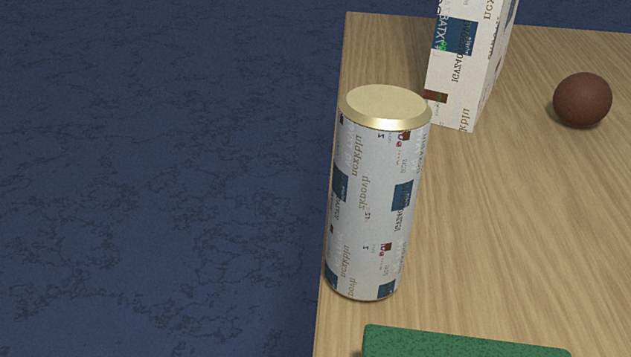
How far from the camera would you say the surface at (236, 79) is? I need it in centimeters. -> 222.4 cm from the camera.
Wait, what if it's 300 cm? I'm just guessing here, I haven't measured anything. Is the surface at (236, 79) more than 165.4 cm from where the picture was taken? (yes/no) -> Yes.
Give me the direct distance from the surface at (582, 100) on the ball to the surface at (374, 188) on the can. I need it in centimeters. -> It's about 34.9 cm.
